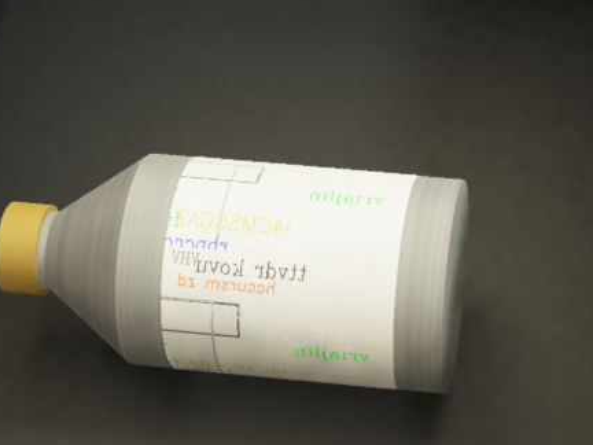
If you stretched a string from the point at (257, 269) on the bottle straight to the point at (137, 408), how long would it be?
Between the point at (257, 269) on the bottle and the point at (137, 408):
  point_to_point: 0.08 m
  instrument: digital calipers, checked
0.08 m
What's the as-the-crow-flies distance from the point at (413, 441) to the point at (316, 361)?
0.049 m
